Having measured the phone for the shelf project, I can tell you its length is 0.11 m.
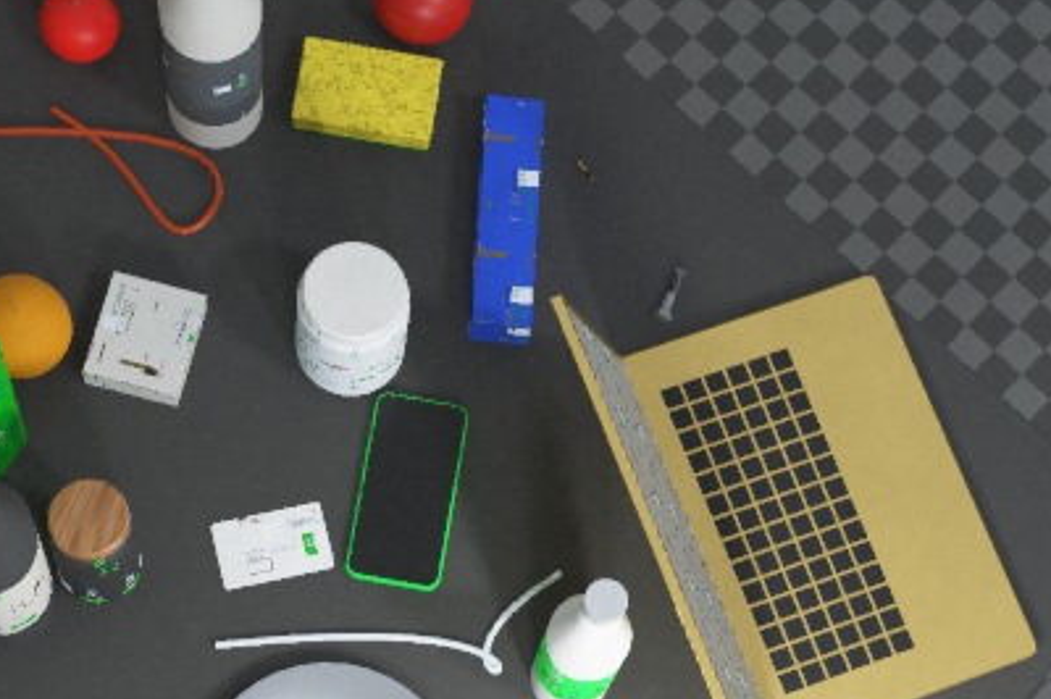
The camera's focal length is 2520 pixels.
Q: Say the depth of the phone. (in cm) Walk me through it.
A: True size = 11.0 cm (given)
Edge pixels: (391, 581), (423, 400)
Apparent size = sqrt((423 - 391)^2 + (581 - 400)^2) = 184 px
Depth = focal length * true size / apparent size = 2520 * 11.0 / 184 = 150.7 cm
